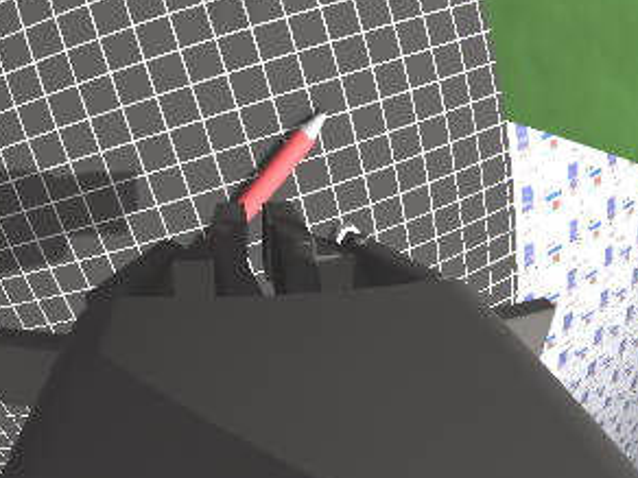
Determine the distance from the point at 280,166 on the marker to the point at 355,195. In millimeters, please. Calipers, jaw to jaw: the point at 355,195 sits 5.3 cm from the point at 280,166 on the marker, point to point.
53
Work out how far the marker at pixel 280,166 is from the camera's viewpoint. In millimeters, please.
238
